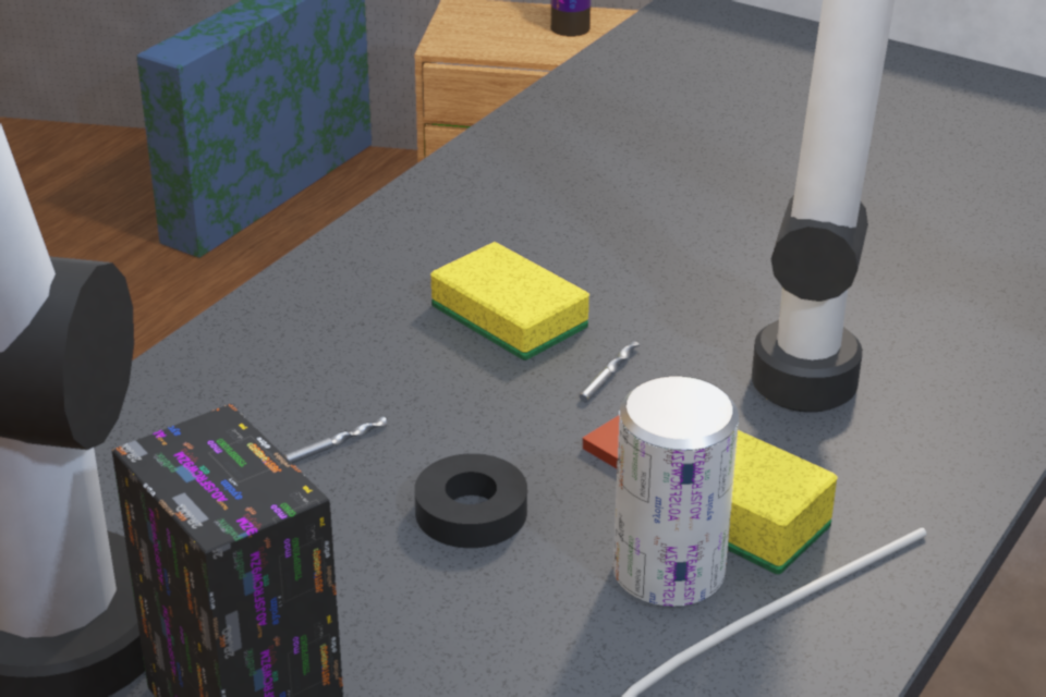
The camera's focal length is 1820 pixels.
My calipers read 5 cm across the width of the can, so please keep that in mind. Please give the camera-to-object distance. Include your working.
Actual size ≈ 5.0 cm (from the question)
Opposite edges: (617, 487), (731, 497)
Size in the image = √((731 - 617)² + (497 - 487)²) = 114 px
Depth = focal length · actual size / size in the image = 1820 · 5.0 / 114 = 79.8 cm
